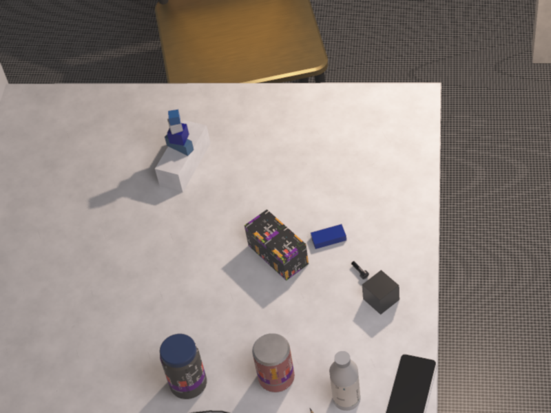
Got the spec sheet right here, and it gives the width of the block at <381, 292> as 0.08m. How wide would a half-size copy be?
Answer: 0.04m
